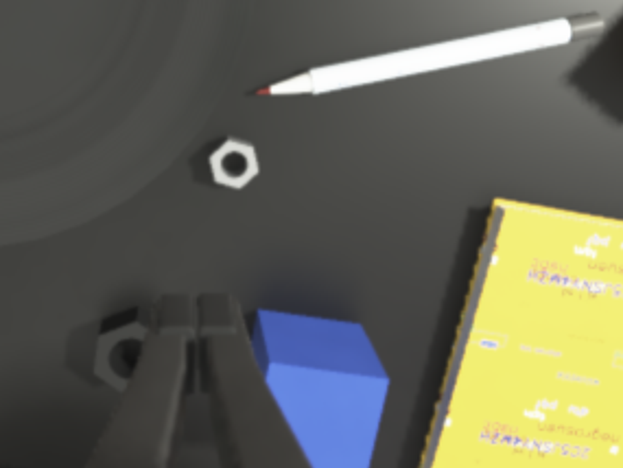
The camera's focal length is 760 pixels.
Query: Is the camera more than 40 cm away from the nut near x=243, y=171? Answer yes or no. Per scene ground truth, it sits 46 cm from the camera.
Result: Yes.
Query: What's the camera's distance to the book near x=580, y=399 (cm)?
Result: ~54 cm.
